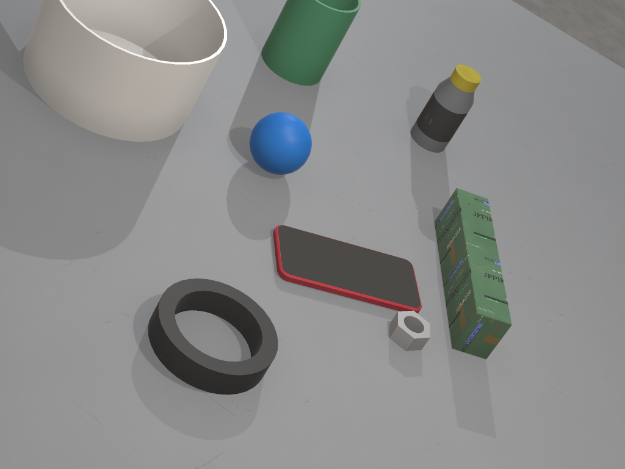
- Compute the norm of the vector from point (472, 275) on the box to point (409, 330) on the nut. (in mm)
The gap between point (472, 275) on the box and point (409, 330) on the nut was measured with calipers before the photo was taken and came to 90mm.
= 90
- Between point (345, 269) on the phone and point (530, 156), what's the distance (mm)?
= 400
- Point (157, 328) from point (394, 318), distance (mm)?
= 247
